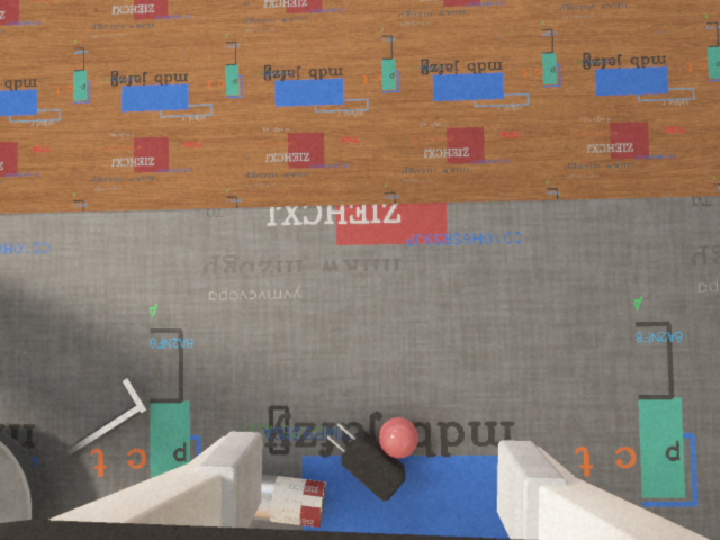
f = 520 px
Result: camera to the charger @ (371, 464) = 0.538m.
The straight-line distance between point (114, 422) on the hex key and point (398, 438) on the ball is 0.318m.
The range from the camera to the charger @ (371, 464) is 0.538m.
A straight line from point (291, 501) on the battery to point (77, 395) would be 0.278m long.
